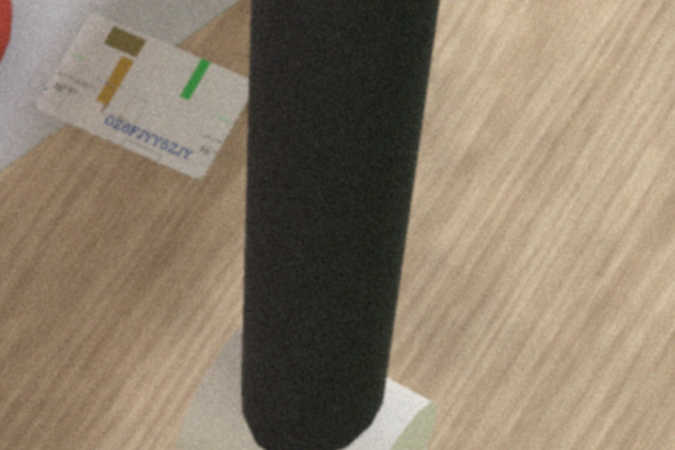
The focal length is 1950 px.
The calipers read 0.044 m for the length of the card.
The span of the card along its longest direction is 0.044 m.
